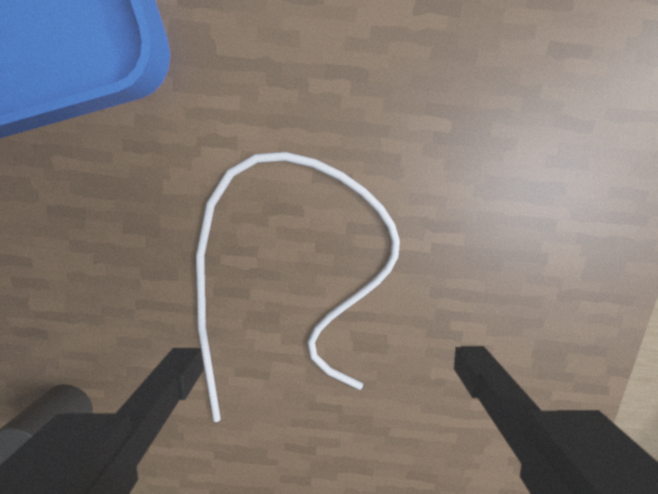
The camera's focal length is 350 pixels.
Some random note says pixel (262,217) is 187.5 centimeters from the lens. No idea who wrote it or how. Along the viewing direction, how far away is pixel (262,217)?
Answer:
26 centimeters.
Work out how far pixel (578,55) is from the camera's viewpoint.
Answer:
22.9 centimeters.
